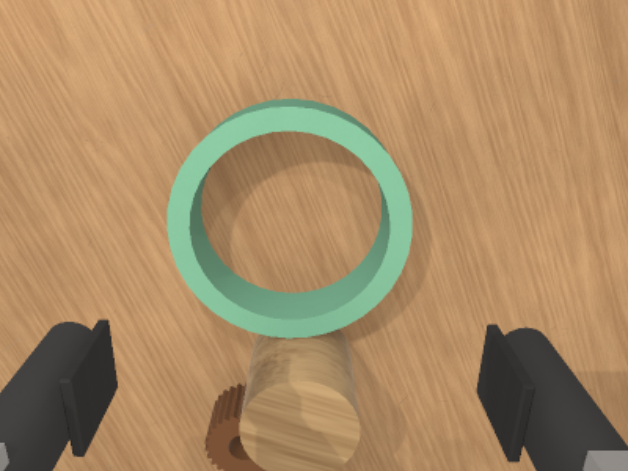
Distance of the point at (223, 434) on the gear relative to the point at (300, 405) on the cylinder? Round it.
Around 6 centimeters.
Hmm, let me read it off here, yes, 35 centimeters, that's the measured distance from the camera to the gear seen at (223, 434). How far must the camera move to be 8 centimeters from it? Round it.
27 centimeters.
